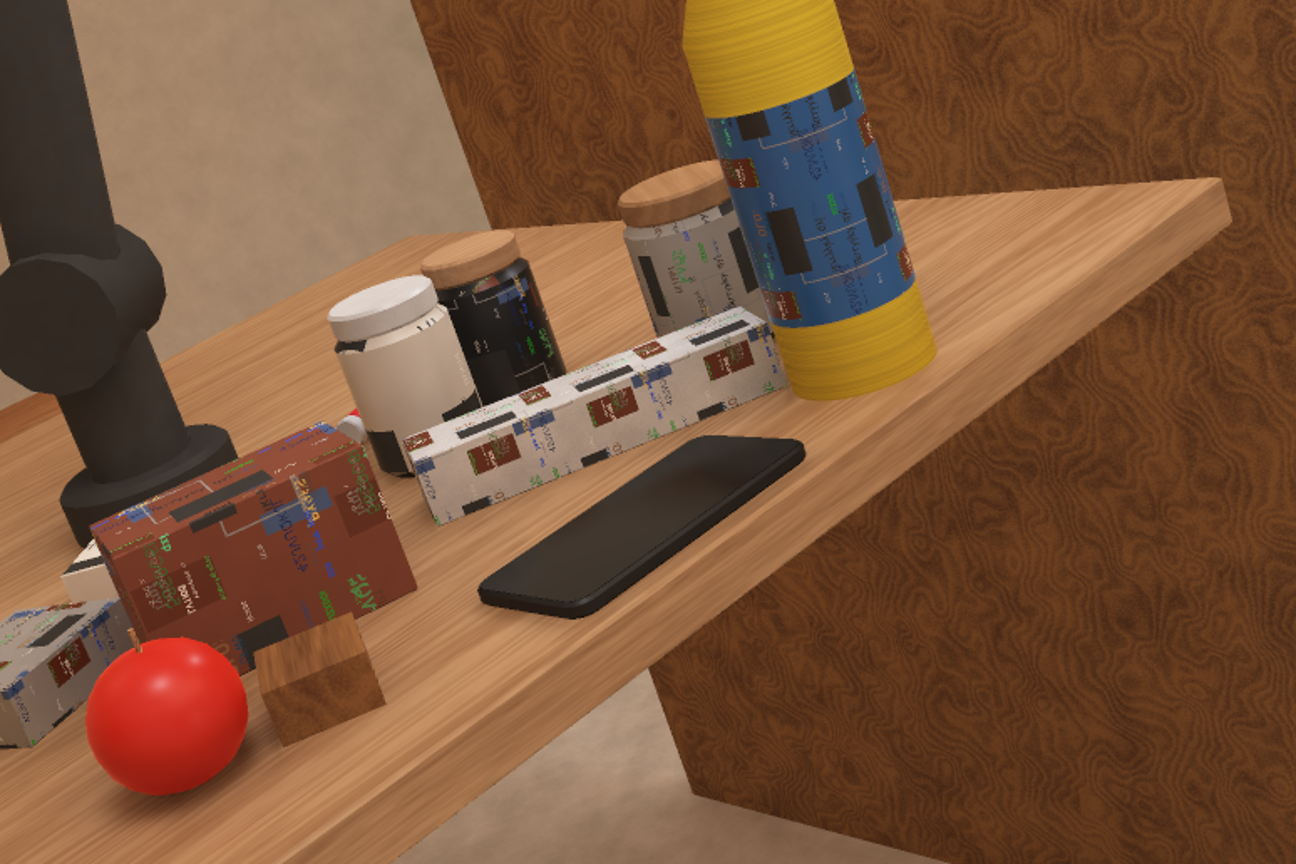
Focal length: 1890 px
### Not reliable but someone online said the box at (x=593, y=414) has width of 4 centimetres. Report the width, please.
5 centimetres

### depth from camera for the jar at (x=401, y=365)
101 centimetres

